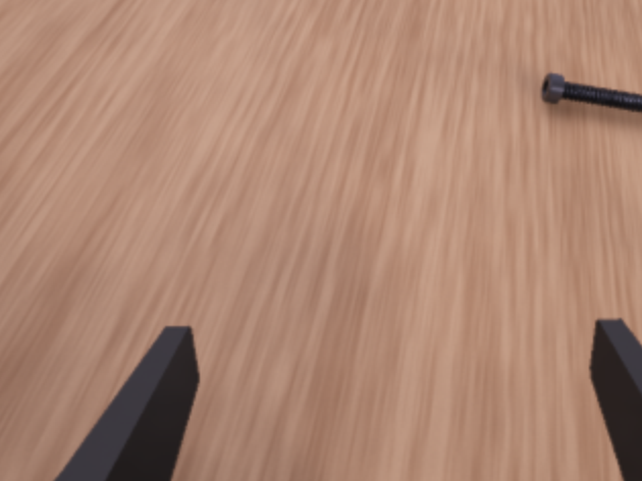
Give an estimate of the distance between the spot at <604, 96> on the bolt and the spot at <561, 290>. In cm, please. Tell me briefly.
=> They're about 9.9 cm apart.
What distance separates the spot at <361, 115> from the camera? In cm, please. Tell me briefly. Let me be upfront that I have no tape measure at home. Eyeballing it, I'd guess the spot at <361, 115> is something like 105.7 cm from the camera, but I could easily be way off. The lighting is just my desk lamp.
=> Maybe 26.6 cm.
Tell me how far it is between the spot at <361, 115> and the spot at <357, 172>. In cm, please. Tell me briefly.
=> Roughly 3 cm.
